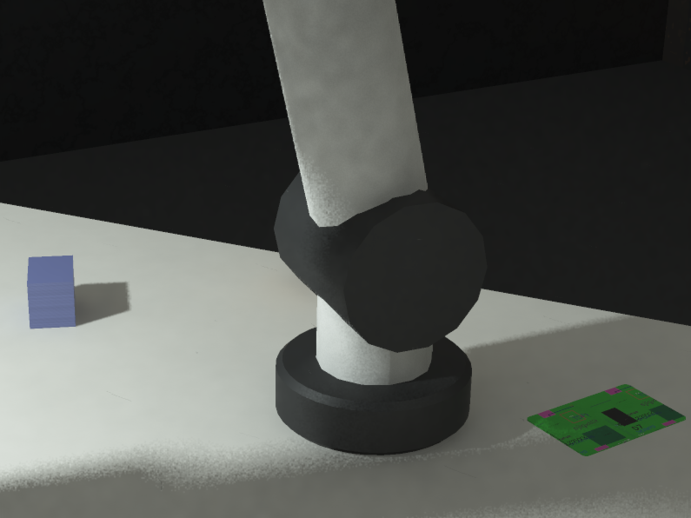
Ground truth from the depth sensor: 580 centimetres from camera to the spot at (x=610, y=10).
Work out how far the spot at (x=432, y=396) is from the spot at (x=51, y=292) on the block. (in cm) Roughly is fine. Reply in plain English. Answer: Straight-line distance, the spot at (x=51, y=292) on the block to the spot at (x=432, y=396): 38 centimetres.
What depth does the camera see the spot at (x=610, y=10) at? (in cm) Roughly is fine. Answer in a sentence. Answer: The camera is separated from the spot at (x=610, y=10) by 580 centimetres.
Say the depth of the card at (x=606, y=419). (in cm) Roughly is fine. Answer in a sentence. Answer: The z-distance from the camera to the card at (x=606, y=419) is 122 centimetres.
